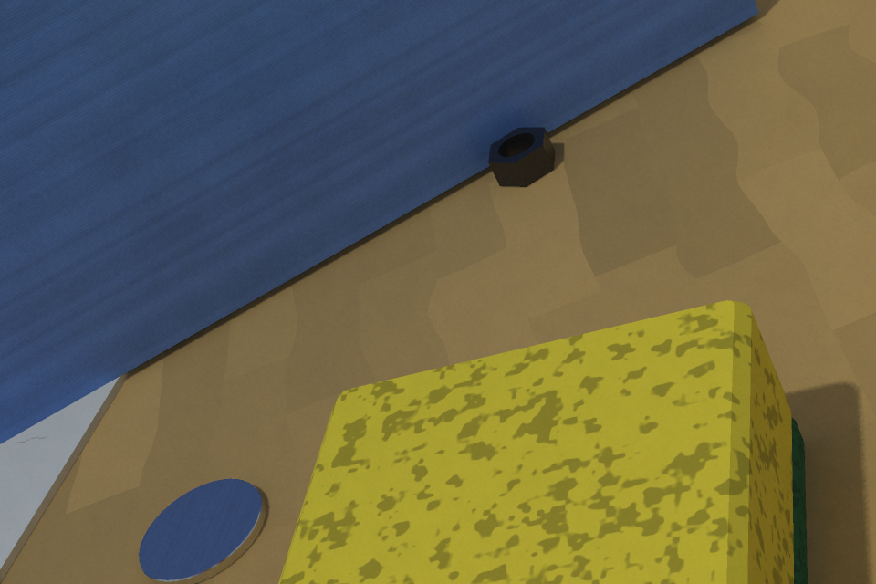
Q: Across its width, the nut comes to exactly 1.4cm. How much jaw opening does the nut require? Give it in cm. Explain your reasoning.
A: Physical size = 1.4 cm (given)
So the width is 1.4 cm.
